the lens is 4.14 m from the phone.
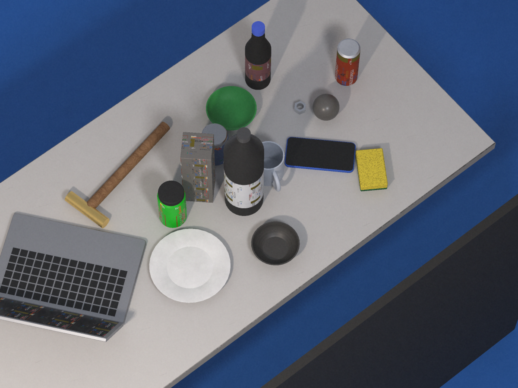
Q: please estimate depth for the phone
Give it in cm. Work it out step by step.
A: Distance from the camera ≈ 414.0 cm (from the question)
Answer: 414.0 cm
